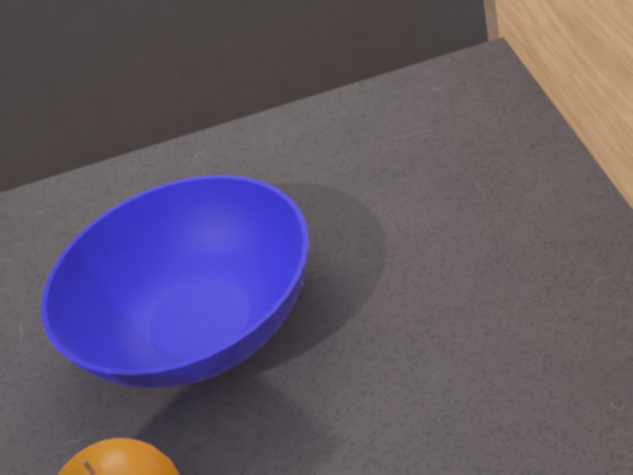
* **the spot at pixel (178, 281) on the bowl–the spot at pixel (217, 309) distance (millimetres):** 42
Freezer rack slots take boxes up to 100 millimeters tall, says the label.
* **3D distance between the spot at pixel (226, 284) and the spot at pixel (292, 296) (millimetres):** 96
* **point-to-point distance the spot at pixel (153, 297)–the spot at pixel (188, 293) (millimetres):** 24
